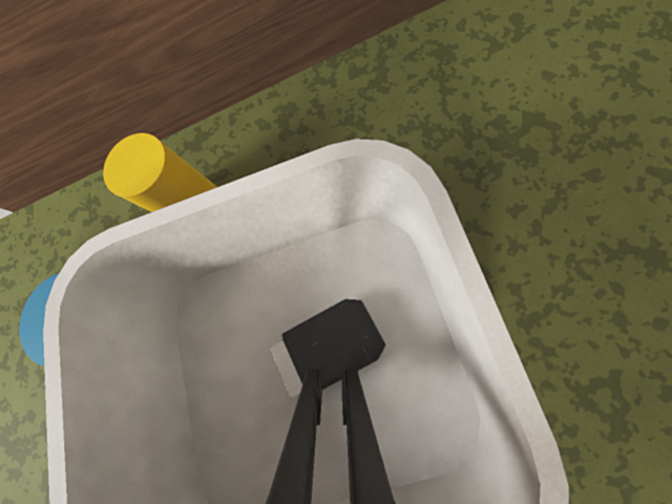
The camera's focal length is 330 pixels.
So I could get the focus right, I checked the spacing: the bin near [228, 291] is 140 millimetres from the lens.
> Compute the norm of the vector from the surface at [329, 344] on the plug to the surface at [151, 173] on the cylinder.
around 85 millimetres
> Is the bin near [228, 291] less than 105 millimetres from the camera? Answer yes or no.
no
